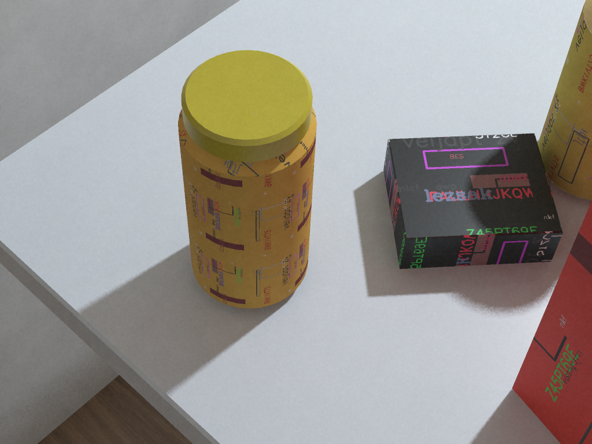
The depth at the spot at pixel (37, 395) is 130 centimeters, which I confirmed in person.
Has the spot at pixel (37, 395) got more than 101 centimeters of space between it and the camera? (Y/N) Y.
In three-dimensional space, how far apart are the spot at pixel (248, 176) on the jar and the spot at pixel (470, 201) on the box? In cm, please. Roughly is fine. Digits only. 18
